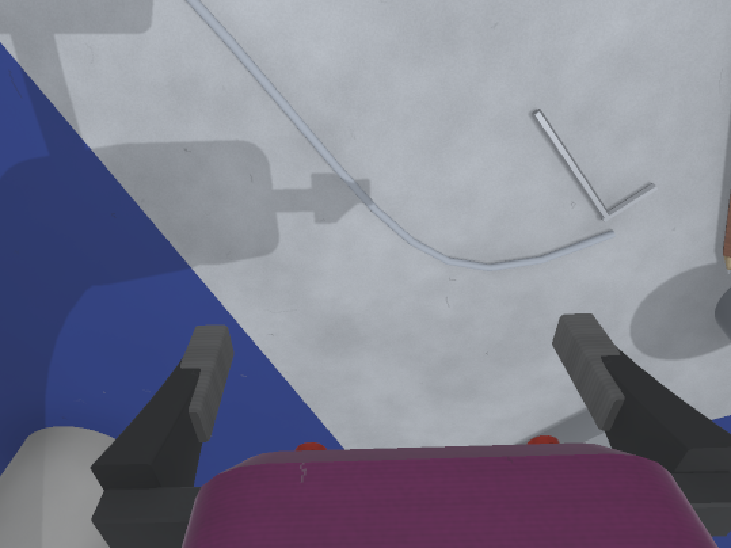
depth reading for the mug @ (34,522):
26.2 cm
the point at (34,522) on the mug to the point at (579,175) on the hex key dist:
36.1 cm
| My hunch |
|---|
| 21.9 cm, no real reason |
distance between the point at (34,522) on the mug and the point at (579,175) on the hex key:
36.1 cm
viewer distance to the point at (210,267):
23.7 cm
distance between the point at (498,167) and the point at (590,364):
12.8 cm
